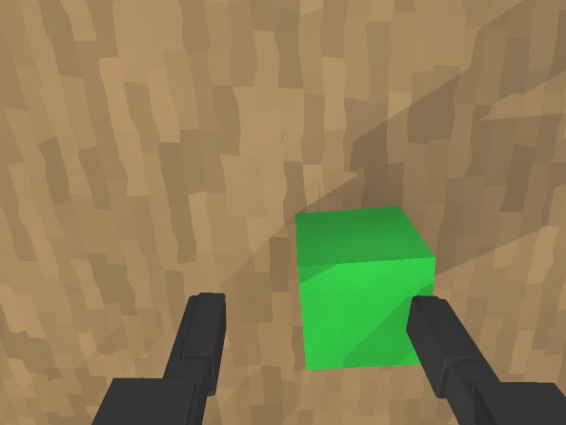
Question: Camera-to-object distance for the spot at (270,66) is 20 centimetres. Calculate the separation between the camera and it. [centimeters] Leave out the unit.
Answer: 20

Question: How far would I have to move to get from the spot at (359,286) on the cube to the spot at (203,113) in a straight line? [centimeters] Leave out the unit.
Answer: 12.1

